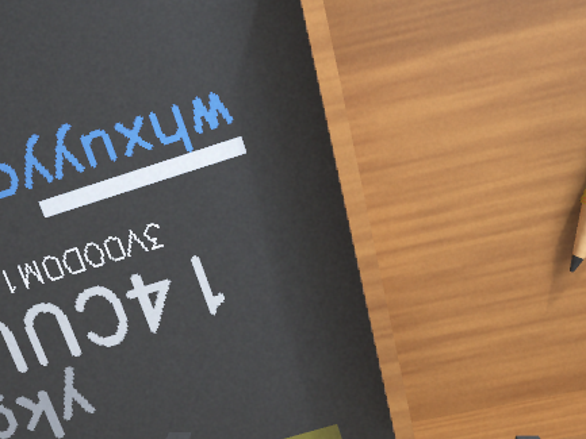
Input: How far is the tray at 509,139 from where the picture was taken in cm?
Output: 18.1 cm
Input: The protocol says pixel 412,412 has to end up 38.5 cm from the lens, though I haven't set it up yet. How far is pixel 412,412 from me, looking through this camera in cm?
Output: 20.4 cm
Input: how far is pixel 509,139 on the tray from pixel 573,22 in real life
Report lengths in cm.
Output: 4.2 cm
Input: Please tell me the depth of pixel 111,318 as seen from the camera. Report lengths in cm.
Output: 20.4 cm
